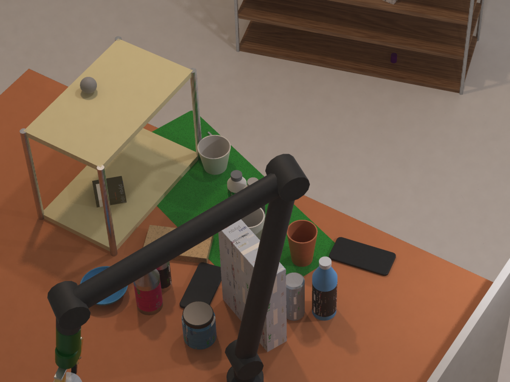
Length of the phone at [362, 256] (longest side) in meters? 0.16
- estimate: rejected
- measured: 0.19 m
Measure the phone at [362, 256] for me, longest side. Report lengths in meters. 0.19
